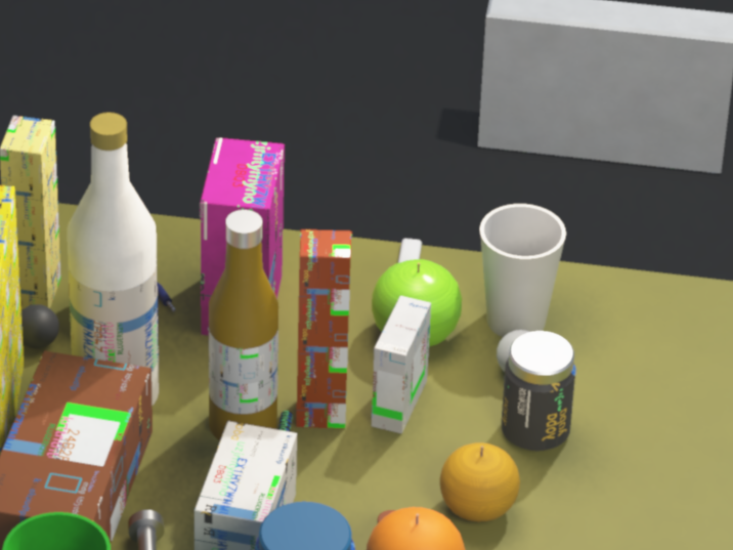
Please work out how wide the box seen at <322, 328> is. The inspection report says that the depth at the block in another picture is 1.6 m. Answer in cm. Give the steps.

Distance from the camera: about 285.6 cm
Endpoints: (298, 328), (347, 329)
Apparent size = sqrt((347 - 298)^2 + (329 - 328)^2) = 49 px
Focal length: about 3340 px
Physical size = distance from the camera * apparent size / focal length = 285.6 * 49 / 3340 = 4.2 cm
